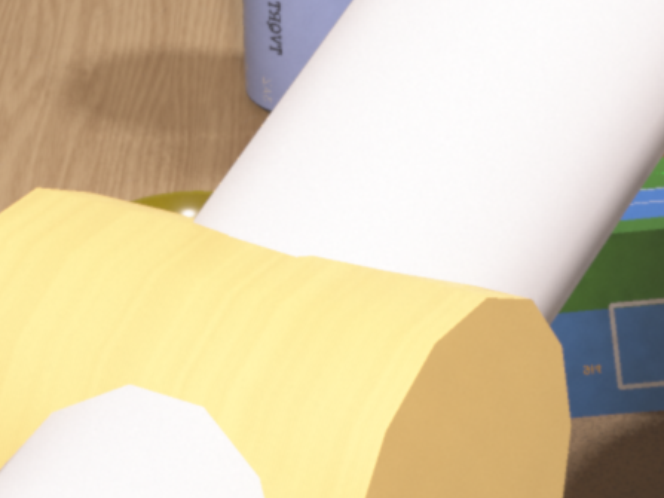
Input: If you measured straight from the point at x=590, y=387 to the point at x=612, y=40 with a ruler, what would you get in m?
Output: 0.496 m
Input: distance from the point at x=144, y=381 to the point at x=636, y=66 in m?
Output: 0.126 m
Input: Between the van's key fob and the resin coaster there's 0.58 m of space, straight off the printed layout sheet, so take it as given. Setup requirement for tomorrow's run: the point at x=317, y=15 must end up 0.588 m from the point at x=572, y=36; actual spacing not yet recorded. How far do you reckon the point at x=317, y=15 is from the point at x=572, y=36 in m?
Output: 0.984 m
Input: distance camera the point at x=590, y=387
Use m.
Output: 1.263 m
